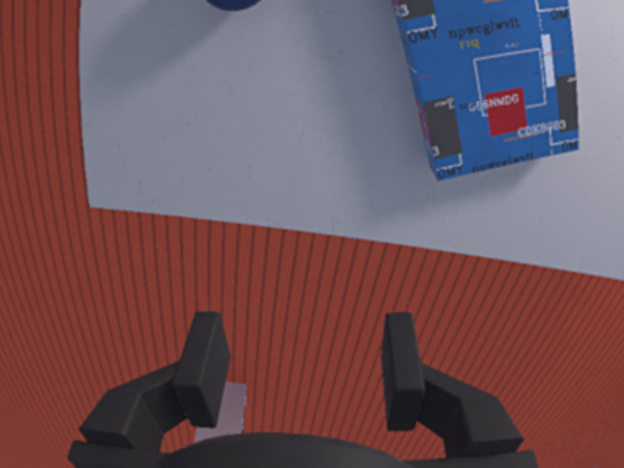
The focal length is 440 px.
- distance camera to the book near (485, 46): 30.7 cm
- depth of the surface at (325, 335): 148.8 cm
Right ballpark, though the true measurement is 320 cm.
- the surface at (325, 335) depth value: 320 cm
